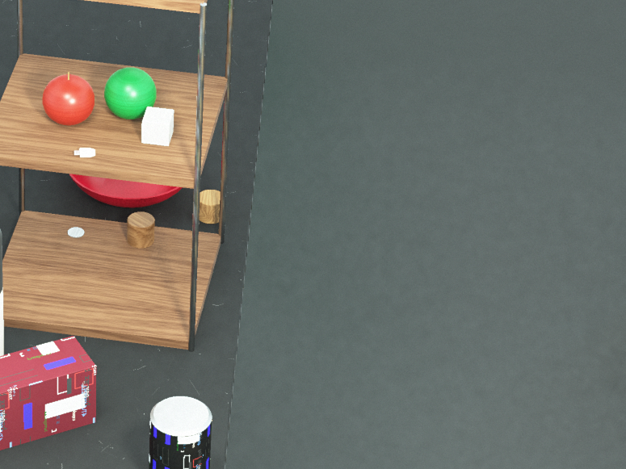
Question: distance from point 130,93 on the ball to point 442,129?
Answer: The distance is about 1.86 m.

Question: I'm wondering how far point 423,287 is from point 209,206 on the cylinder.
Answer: I get 1.14 m.

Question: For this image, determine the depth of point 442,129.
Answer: I'd say 5.27 m.

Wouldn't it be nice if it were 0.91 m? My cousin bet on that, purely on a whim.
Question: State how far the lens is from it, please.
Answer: That's 5.27 m.

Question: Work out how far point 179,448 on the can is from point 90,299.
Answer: Close to 0.41 m.

